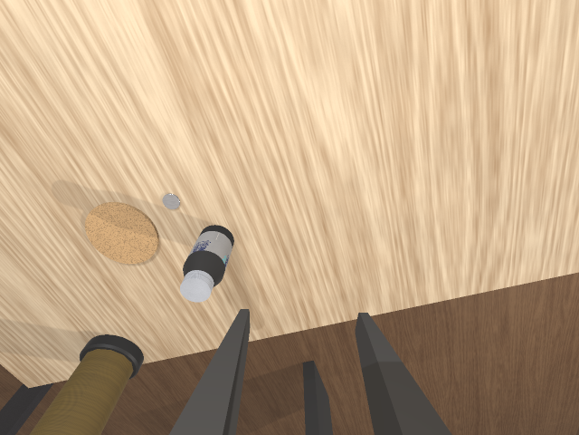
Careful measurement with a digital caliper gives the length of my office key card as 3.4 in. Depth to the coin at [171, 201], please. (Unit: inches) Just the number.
13.3

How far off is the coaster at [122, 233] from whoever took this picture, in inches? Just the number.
14.1

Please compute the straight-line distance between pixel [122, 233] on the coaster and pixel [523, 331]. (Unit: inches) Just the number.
87.8

